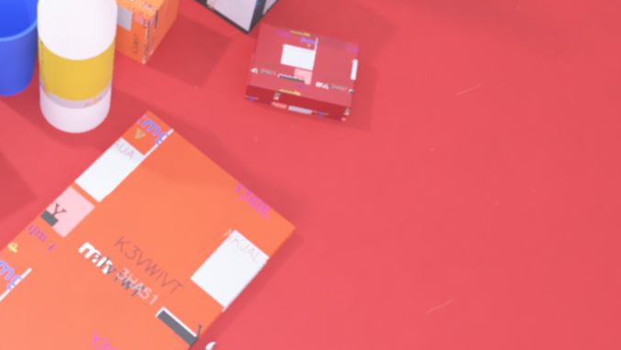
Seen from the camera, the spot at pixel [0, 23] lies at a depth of 893 mm.
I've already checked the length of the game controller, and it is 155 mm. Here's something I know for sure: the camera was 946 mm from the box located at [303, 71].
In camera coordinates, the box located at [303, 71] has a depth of 946 mm.
